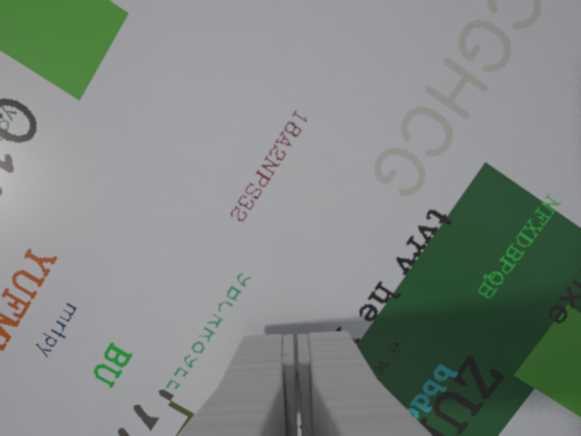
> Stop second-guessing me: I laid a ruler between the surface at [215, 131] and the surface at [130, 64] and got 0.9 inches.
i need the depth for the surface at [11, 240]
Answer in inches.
3.8
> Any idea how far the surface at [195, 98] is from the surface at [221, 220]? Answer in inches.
1.1
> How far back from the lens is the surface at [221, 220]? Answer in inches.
3.8
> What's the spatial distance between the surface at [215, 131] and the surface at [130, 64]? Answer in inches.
0.9
